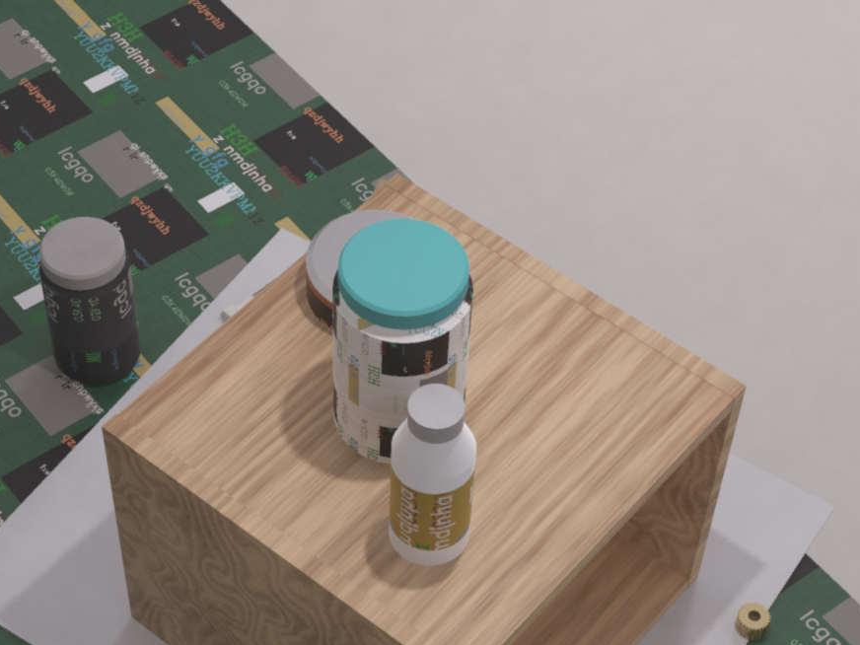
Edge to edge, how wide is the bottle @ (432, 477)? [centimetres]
4.4 cm wide.
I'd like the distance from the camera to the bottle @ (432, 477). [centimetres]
Somewhere near 107.2 cm.
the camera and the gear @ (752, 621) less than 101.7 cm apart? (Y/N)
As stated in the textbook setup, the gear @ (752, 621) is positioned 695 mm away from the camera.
Y
